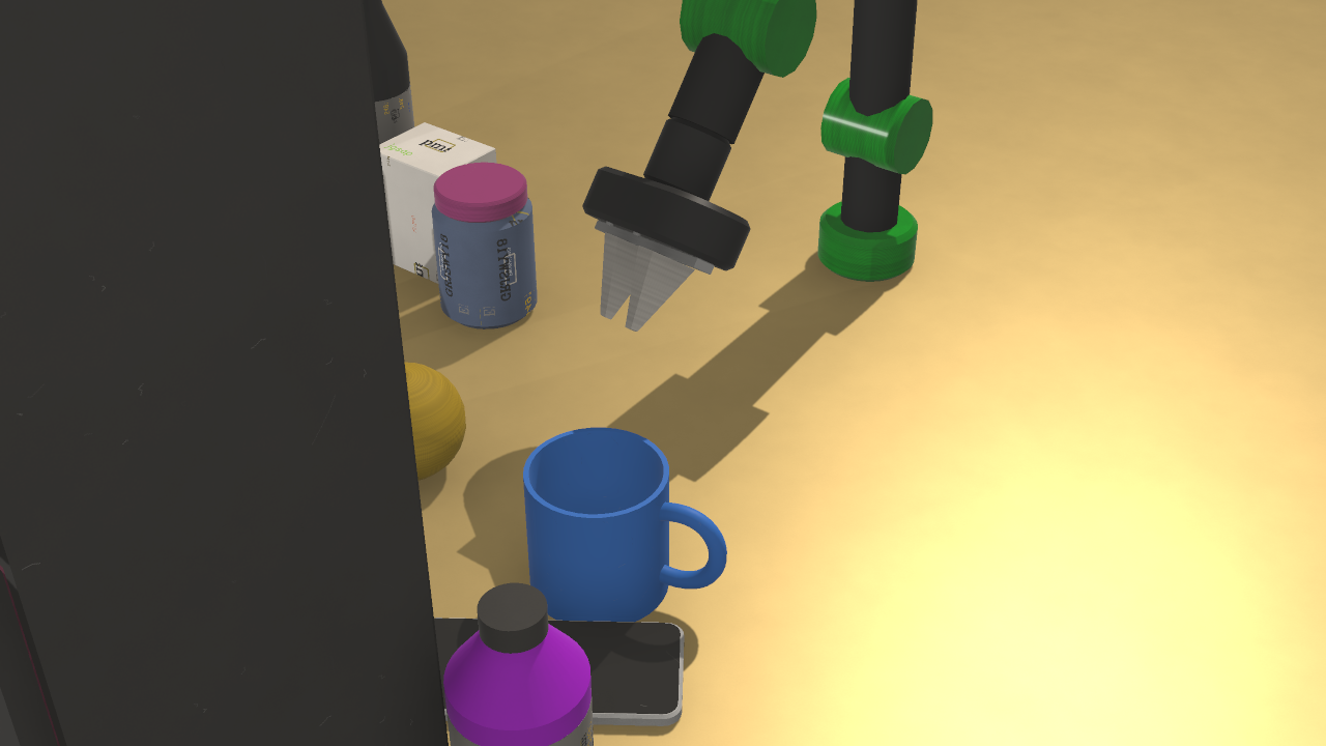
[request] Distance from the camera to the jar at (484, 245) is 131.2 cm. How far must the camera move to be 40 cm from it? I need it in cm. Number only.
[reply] 91.2
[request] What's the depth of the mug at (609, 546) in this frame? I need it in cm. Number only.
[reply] 102
